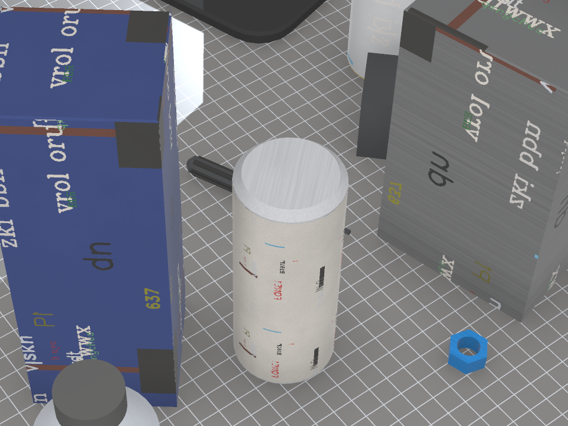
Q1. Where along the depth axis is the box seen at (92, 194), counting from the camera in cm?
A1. 55.8

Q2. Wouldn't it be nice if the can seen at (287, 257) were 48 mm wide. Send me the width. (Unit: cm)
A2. 5.2

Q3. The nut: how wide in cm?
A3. 2

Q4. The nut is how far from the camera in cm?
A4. 70.3

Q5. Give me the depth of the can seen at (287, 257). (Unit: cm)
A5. 60.8

